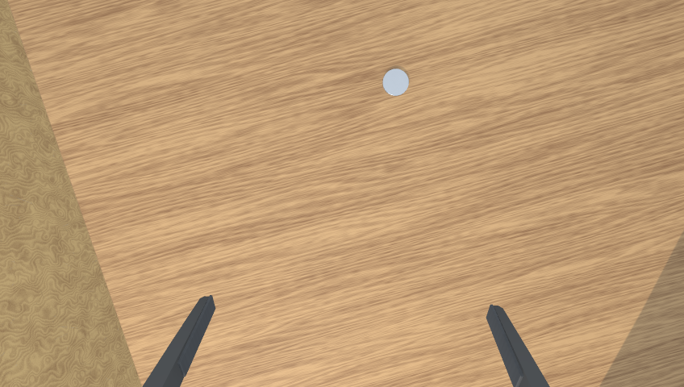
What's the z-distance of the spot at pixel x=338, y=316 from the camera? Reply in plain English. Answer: About 0.349 m from the camera.
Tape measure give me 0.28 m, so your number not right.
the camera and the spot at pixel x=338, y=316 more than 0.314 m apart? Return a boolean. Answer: false
